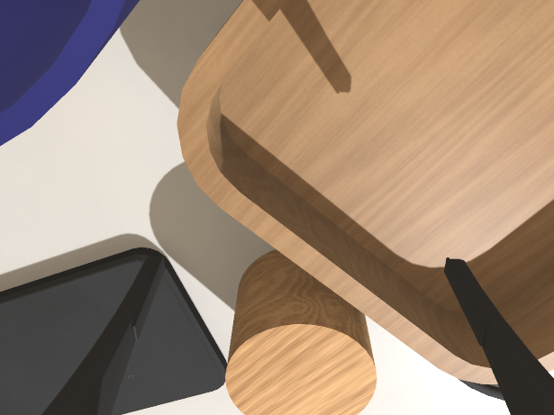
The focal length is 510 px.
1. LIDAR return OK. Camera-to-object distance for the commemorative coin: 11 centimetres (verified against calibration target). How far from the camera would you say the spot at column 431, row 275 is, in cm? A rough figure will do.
19
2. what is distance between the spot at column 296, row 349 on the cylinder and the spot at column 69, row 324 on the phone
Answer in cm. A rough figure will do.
10
